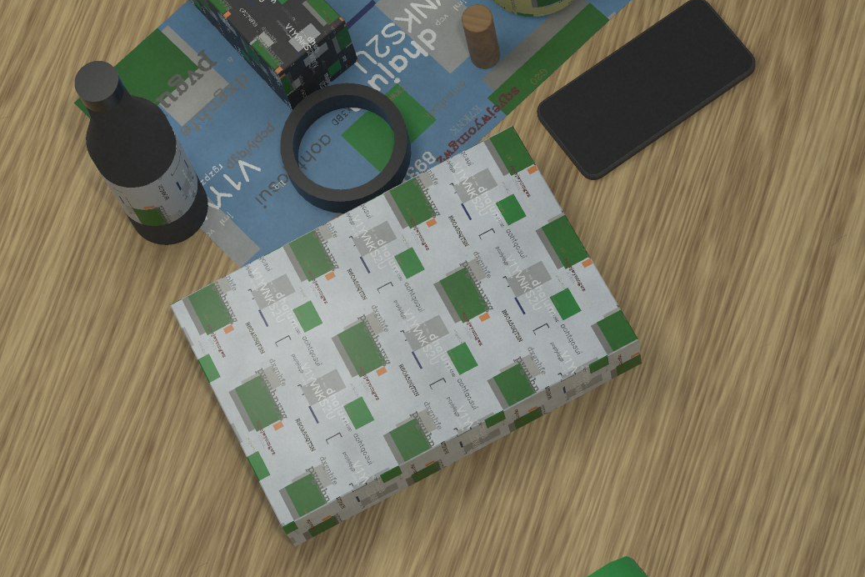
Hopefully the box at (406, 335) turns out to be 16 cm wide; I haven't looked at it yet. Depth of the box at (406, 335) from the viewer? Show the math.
Physical size ≈ 19.4 cm
Opposite edges: (344, 213), (470, 452)
Size in the image = sqrt((470 - 344)^2 + (452 - 213)^2) = 270 px
Focal length ≈ 2520 px
Distance from the camera = focal length * physical size / size in the image = 2520 * 19.4 / 270 = 181.1 cm
